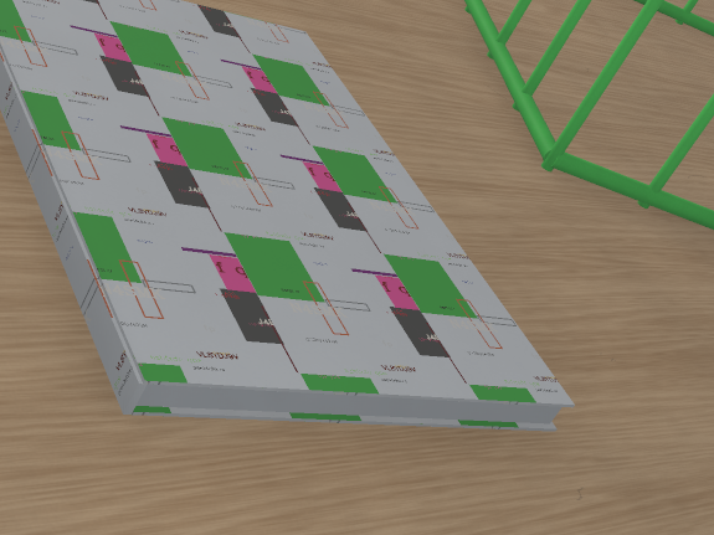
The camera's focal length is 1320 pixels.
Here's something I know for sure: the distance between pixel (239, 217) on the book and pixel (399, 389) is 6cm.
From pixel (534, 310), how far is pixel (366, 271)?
Straight line: 7cm.
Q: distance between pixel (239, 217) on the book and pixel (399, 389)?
6cm
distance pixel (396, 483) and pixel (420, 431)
It comes to 2cm.
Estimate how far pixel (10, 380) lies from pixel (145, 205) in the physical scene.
Straight line: 7cm.
